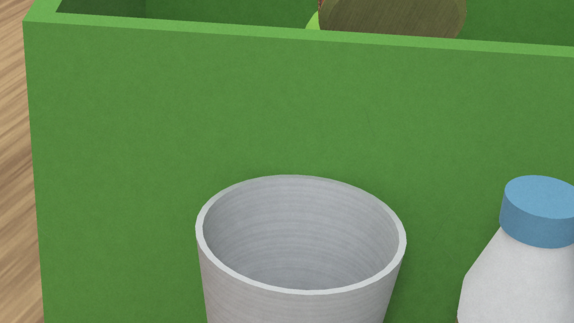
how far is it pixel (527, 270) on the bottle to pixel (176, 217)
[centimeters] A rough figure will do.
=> 18 centimeters
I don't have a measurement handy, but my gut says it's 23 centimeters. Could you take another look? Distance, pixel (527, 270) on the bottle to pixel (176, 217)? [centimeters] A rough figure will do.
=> 18 centimeters
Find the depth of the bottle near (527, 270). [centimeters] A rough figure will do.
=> 38 centimeters
